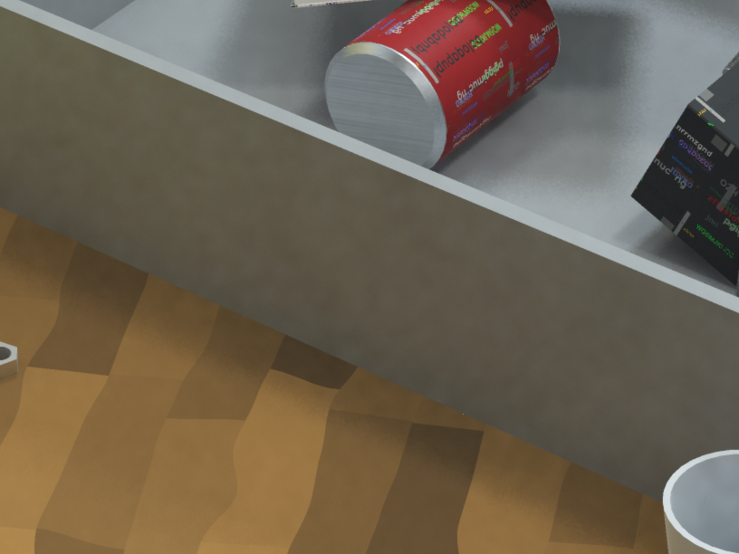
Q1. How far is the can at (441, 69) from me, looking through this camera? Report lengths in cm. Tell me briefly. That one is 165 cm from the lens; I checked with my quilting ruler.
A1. Depth: 165 cm.

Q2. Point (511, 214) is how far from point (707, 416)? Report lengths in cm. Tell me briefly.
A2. 11 cm

